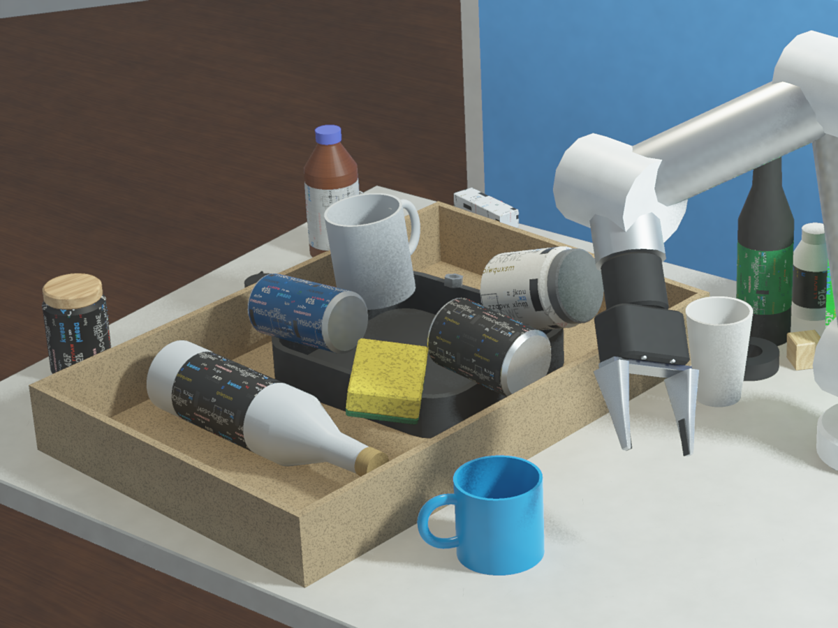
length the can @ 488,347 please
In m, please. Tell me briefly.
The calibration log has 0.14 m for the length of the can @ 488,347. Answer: 0.14 m.
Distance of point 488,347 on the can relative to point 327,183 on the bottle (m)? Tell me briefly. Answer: 0.54 m
